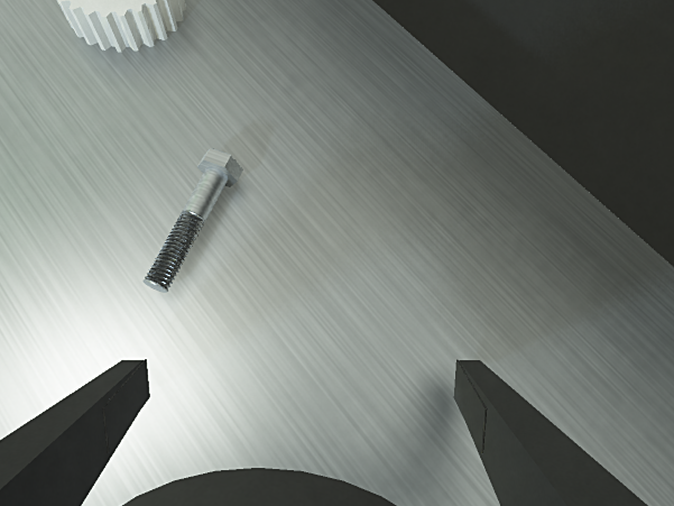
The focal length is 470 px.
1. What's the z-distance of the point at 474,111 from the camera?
8.9 inches
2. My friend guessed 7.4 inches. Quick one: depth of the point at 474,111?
8.9 inches
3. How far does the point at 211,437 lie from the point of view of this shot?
6.4 inches
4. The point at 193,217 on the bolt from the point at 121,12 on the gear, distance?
4.1 inches
